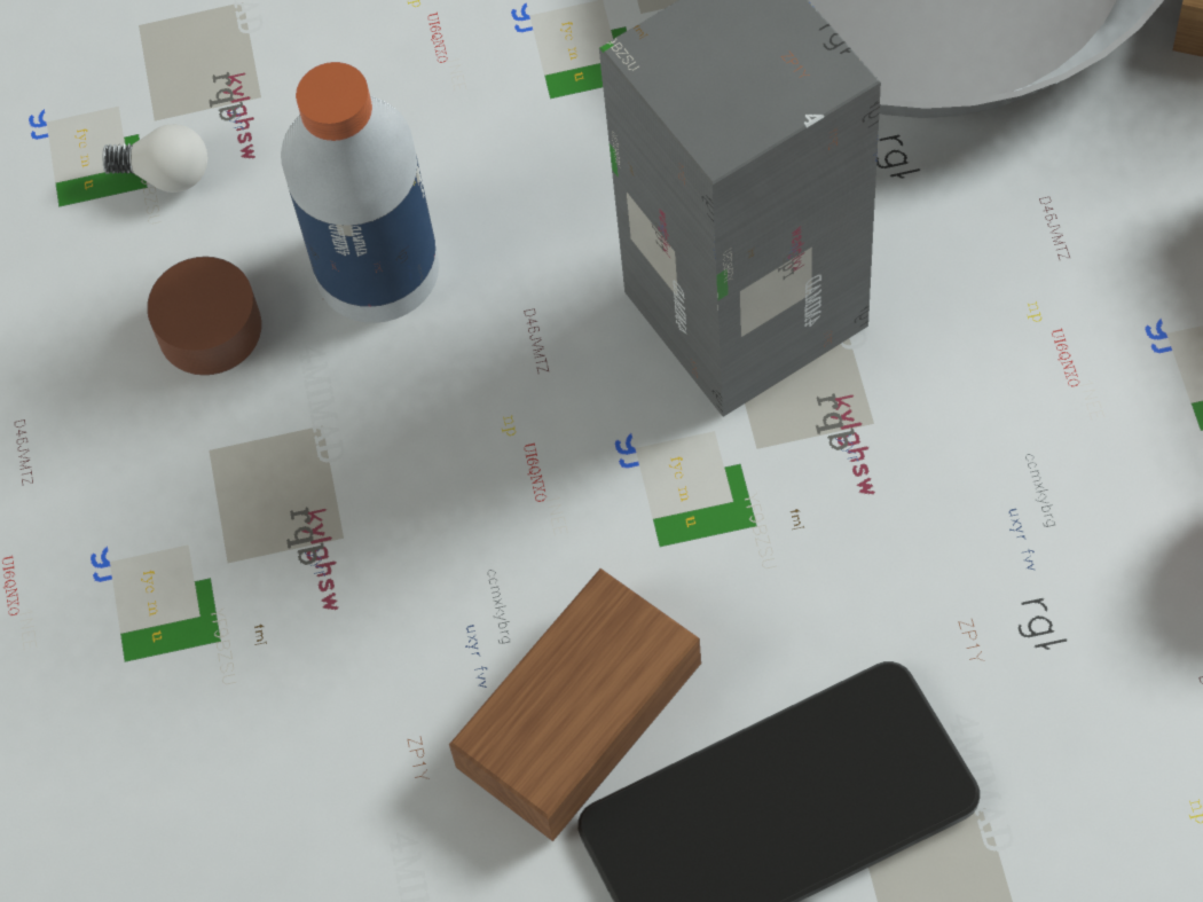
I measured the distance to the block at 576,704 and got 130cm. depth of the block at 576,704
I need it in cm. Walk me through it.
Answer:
Distance = 130.0 cm (your figure)
Answer: 130.0 cm
